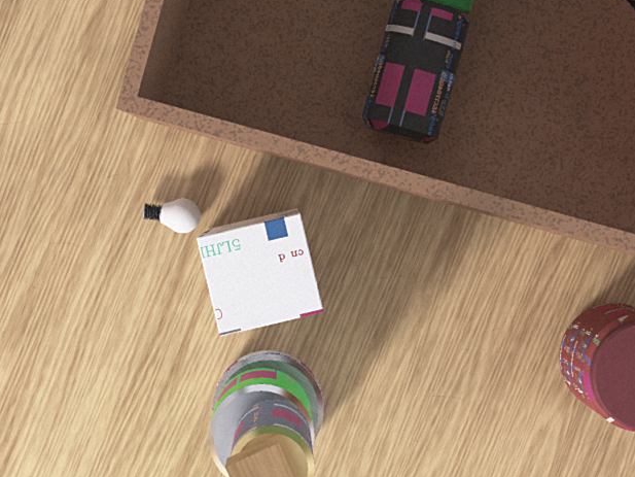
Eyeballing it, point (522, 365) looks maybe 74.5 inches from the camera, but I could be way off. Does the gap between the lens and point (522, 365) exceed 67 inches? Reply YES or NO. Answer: NO
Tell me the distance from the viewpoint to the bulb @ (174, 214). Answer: The bulb @ (174, 214) is at a depth of 51.9 inches.
